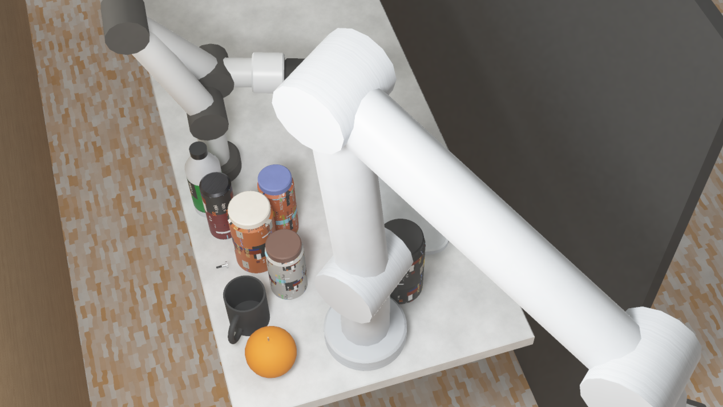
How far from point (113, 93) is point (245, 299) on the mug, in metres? 1.495 metres
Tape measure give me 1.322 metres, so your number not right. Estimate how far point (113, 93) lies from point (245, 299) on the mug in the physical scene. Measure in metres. 1.322 metres
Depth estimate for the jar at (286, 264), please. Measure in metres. 1.405 metres
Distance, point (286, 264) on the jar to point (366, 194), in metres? 0.302 metres
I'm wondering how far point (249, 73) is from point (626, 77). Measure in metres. 0.558 metres
